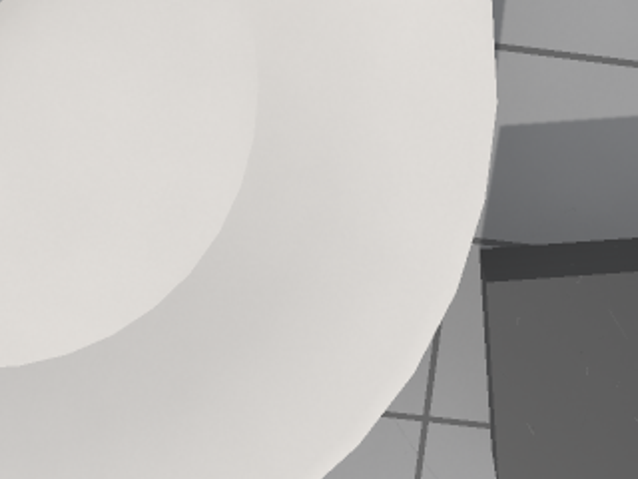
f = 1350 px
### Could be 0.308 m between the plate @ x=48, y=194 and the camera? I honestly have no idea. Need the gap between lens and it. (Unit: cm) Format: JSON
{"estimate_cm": 23.5}

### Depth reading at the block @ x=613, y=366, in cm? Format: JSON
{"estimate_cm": 21.7}

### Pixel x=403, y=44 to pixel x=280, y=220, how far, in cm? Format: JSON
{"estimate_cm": 3.7}

